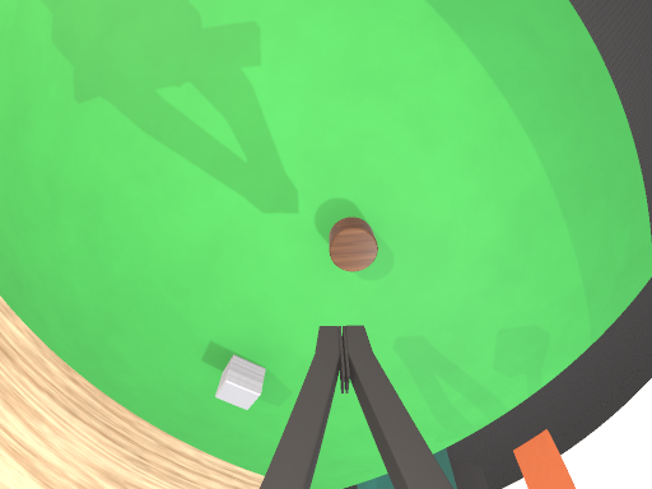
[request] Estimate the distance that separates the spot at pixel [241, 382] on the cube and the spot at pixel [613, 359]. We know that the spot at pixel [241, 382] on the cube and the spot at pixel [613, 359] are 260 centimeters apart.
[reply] 260 centimeters.
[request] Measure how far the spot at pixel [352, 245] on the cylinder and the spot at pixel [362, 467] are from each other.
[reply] 41.5 centimeters.
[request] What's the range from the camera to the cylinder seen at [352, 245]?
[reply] 18.2 centimeters.
